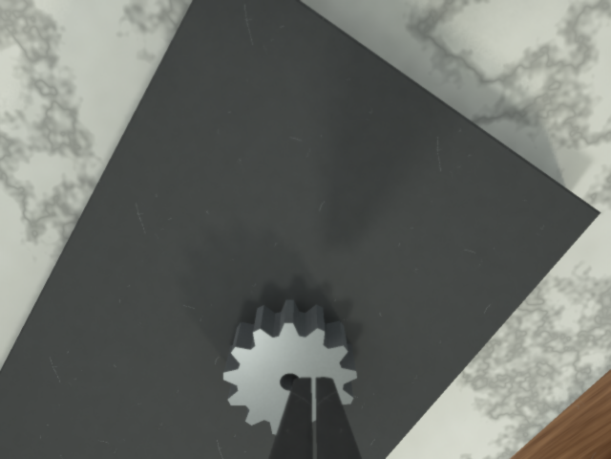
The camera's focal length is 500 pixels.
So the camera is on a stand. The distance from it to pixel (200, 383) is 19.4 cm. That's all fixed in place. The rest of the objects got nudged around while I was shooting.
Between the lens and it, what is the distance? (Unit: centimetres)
19.4

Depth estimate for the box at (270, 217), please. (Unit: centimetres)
17.2

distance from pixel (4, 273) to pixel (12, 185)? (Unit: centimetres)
3.8

